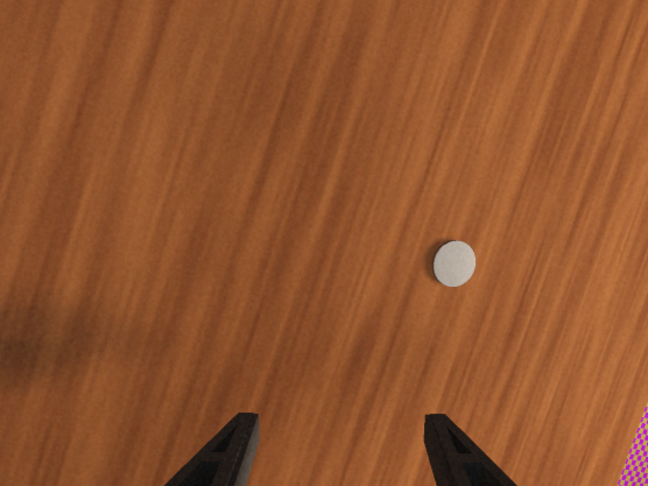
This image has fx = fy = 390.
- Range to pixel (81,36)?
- 13.2 cm
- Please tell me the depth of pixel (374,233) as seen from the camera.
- 16.4 cm
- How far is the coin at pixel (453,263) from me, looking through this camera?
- 17.2 cm
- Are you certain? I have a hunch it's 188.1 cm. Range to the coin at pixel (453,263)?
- 17.2 cm
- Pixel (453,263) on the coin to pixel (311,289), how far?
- 6.5 cm
